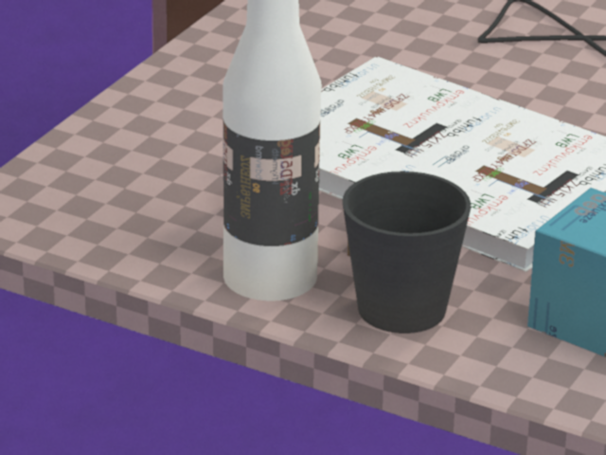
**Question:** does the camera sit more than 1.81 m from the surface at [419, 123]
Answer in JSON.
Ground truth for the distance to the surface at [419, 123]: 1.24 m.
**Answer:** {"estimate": false}

